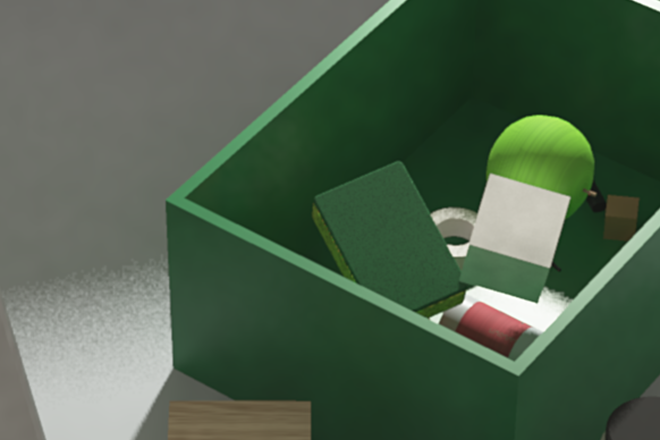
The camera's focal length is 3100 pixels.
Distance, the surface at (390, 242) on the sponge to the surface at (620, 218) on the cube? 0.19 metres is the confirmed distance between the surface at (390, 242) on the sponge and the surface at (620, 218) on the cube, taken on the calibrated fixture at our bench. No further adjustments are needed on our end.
0.19 metres
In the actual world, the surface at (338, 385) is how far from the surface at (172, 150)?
0.28 metres
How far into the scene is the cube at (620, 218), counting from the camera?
1.85 metres
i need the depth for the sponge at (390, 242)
1.73 metres
